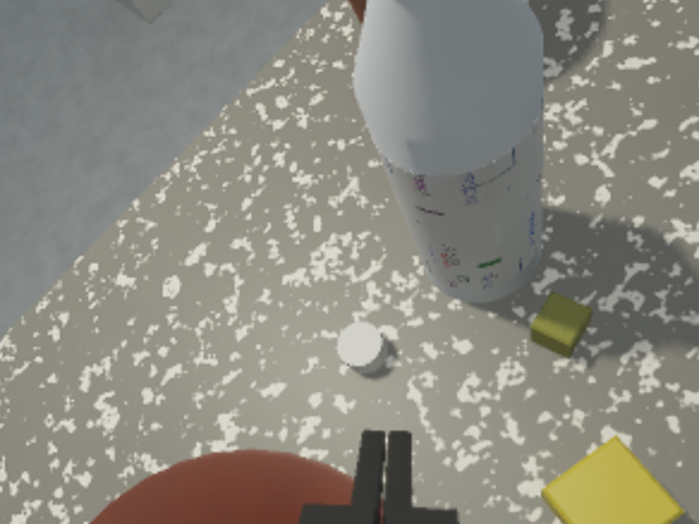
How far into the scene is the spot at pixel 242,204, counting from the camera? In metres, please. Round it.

0.35 m.

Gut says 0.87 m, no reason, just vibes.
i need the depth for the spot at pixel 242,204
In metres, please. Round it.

0.35 m.

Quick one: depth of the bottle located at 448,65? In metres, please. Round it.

0.16 m.

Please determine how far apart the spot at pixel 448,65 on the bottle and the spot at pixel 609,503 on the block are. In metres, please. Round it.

0.15 m.

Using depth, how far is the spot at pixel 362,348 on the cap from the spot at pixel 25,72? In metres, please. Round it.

2.05 m.

